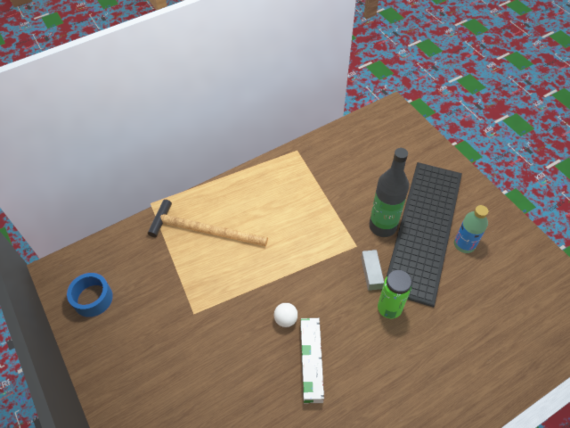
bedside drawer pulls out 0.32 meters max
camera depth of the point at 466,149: 2.66 meters
